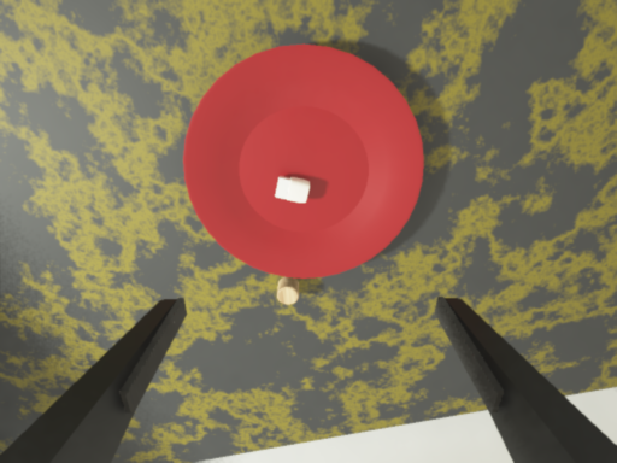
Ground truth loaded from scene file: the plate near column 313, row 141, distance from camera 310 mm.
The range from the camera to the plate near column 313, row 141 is 310 mm.
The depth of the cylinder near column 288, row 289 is 366 mm.
